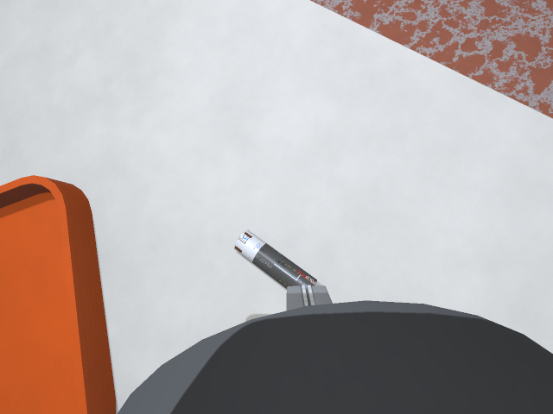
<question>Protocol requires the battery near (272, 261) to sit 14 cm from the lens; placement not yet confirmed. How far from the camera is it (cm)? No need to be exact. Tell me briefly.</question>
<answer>I'd say 18 cm.</answer>
